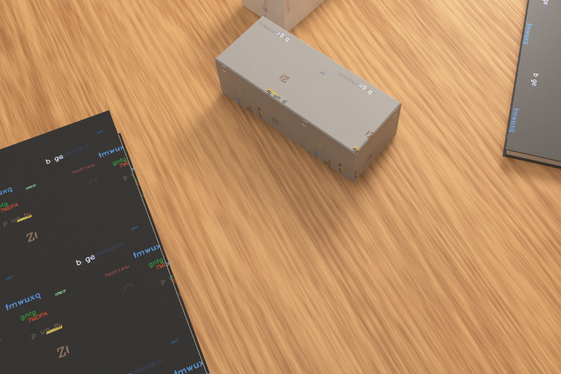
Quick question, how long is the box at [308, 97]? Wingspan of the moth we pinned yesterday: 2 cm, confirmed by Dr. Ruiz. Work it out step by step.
Distance from the camera: about 43.3 cm
Edge pixels: (232, 43), (384, 147)
Size in pixels = sqrt((384 - 232)^2 + (147 - 43)^2) = 184 px
Focal length: about 670 px
Actual size = distance from the camera * size in pixels / focal length = 43.3 * 184 / 670 = 11.9 cm
